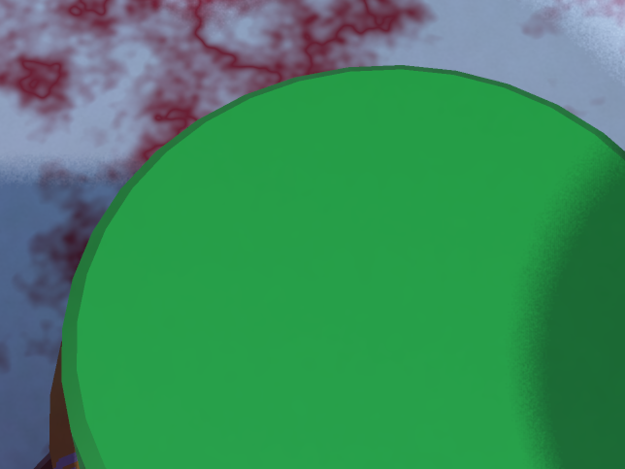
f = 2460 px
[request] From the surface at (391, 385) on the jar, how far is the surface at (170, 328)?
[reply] It comes to 0.027 metres.
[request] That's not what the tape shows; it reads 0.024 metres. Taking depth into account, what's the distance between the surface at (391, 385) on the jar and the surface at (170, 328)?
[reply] It's 0.024 metres.
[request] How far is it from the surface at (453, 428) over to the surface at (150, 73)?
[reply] 0.139 metres
